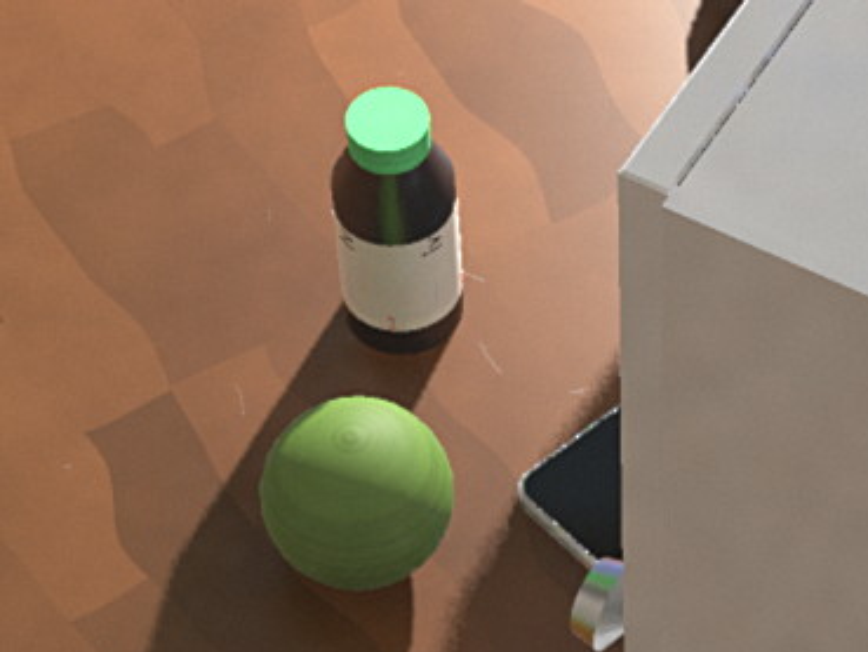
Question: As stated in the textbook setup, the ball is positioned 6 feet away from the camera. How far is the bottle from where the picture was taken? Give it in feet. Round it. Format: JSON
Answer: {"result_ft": 6}

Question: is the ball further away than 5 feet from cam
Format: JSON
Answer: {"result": true}

